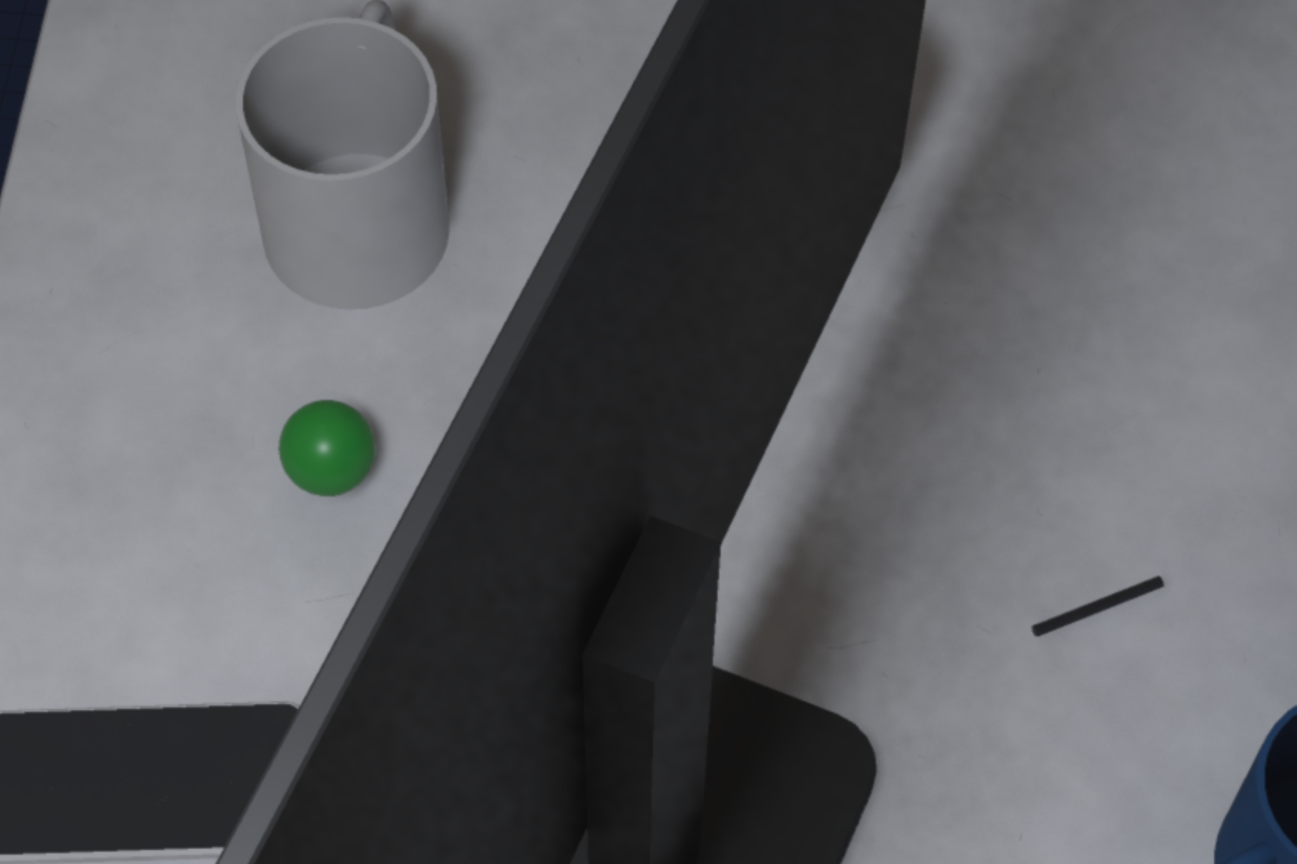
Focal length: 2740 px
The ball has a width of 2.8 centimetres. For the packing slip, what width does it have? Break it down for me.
Actual span ≈ 2.8 cm (your figure)
So the width is 2.8 cm.
